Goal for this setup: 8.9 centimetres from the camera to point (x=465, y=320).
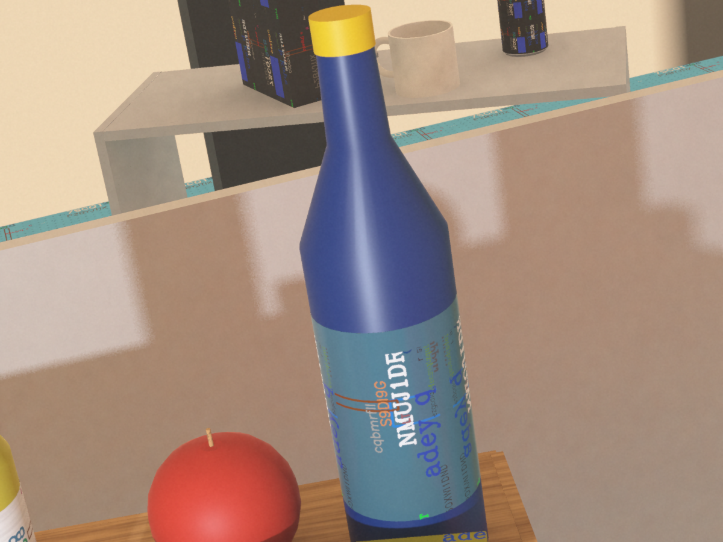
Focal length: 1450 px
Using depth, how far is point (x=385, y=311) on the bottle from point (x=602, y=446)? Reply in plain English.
A string stretched from point (x=385, y=311) on the bottle to point (x=602, y=446) would measure 79.5 centimetres.
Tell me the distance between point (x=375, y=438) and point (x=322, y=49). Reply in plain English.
As the crow flies, point (x=375, y=438) to point (x=322, y=49) is 19.9 centimetres.
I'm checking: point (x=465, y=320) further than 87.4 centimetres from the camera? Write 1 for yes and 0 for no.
1
